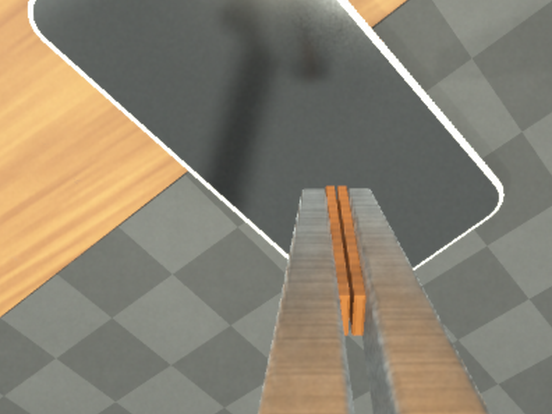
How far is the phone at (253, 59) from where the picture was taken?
approximately 16.7 centimeters
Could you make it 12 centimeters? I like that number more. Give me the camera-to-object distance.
approximately 16.7 centimeters
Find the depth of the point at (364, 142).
approximately 18.1 centimeters
